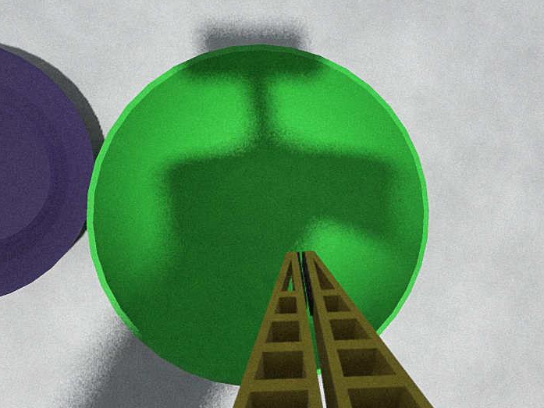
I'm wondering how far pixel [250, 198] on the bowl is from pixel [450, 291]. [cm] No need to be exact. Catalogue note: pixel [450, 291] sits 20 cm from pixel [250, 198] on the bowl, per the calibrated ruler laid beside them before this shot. 20
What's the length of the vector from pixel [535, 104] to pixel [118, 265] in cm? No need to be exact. 37
